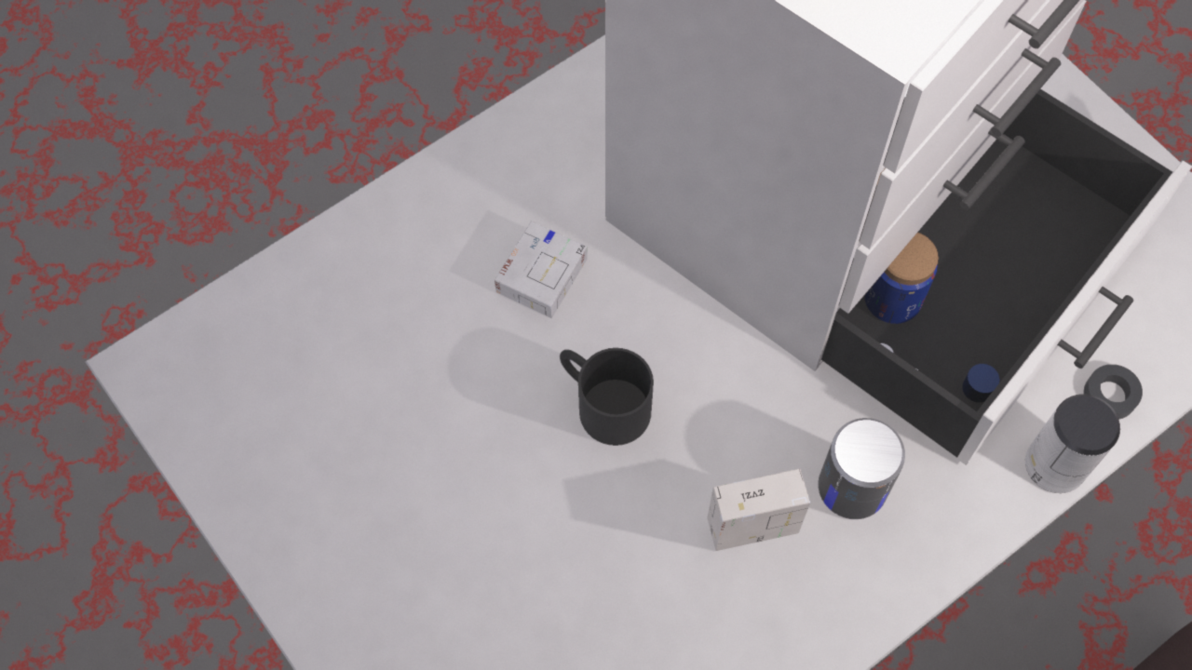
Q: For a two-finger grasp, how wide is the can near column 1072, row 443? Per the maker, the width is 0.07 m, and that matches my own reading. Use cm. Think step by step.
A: Real size = 7.0 cm (your figure)
There's nothing to calculate: the width is 7.0 cm.
